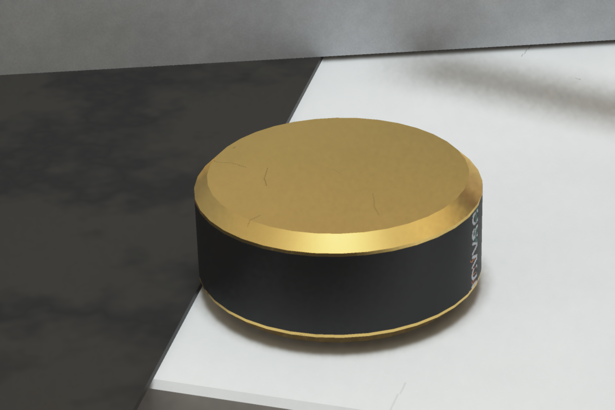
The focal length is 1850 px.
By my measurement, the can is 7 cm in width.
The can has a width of 7 cm.
